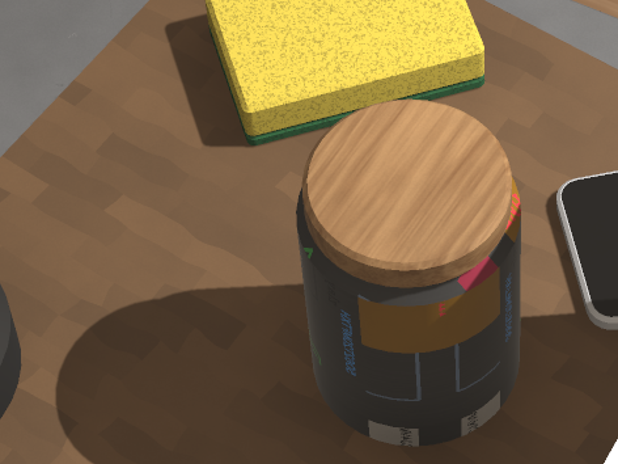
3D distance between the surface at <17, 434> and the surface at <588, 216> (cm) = 24.6
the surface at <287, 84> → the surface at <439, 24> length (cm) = 7
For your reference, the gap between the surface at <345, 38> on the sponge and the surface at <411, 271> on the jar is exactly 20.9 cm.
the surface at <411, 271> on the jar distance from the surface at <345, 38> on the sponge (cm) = 20.9
